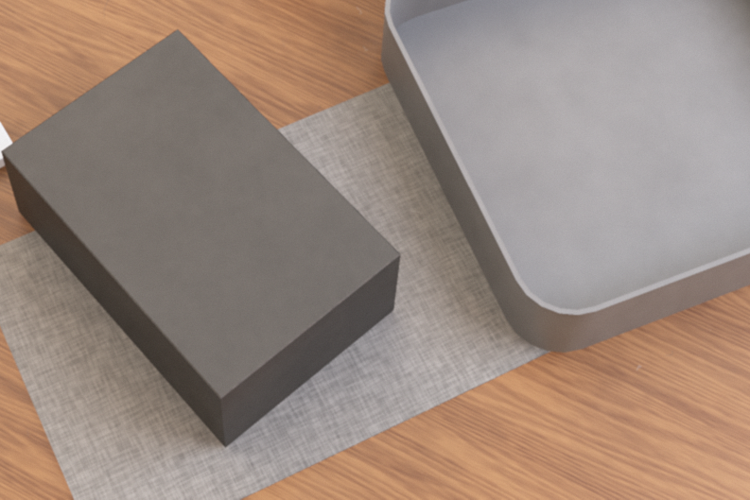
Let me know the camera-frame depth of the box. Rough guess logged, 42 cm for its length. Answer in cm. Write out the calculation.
True size ≈ 23.2 cm
Opposite edges: (86, 92), (325, 365)
Size in pixels = √((325 − 86)² + (365 − 92)²) = 363 px
Focal length ≈ 1690 px
Distance = focal length × true size / size in pixels = 1690 × 23.2 / 363 = 108.0 cm
